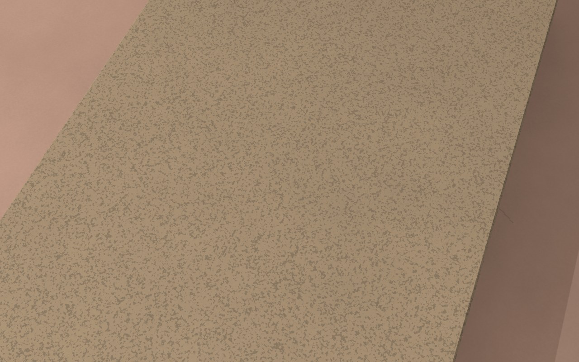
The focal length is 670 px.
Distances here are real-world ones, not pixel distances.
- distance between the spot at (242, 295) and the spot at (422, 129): 89 mm.
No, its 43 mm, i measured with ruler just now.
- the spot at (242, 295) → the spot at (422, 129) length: 43 mm.
